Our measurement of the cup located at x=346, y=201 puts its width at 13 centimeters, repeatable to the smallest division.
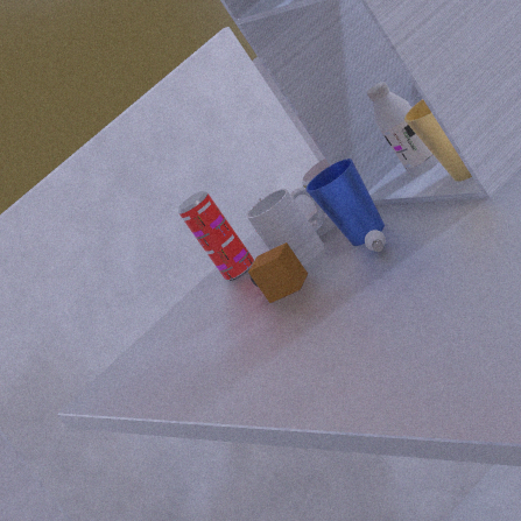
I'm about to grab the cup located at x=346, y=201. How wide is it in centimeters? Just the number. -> 13
